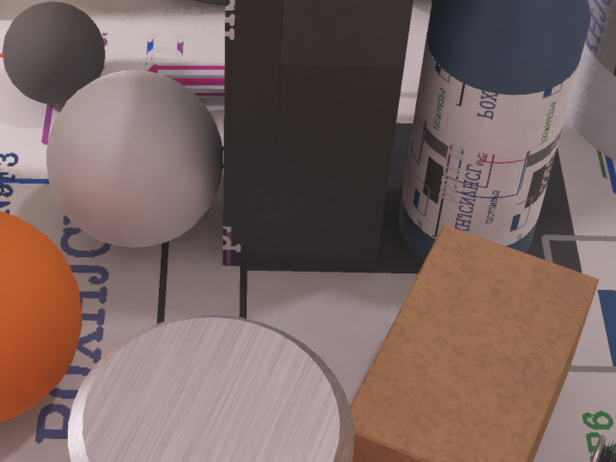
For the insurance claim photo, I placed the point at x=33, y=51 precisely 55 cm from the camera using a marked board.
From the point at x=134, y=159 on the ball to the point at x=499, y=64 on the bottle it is 13 cm.
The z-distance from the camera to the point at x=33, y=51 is 55 cm.
